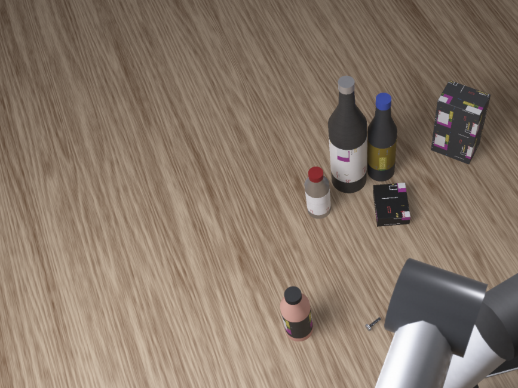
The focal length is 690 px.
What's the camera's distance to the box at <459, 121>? about 143 centimetres
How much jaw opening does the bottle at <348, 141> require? about 7 centimetres
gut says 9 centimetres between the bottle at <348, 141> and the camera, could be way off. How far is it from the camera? about 134 centimetres
